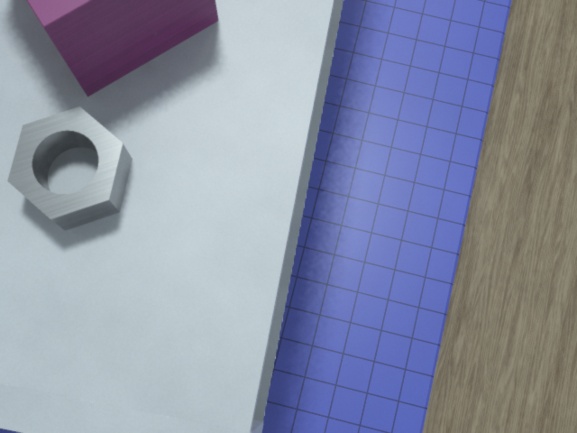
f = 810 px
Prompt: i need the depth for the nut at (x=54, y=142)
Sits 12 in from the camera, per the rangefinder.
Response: 12 in

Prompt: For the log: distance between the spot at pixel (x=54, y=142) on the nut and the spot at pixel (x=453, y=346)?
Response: 39.7 in

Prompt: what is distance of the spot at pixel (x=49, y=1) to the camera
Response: 10.4 in

